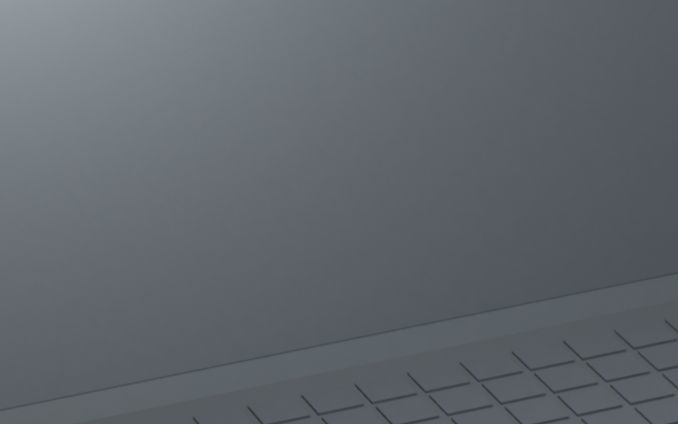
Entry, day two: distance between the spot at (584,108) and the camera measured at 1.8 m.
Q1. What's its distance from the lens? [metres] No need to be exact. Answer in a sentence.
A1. The distance from the camera to the spot at (584,108) is 1.8 m.

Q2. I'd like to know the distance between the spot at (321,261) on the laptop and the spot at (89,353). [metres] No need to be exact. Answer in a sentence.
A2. The distance from the spot at (321,261) on the laptop to the spot at (89,353) is 0.1 m.

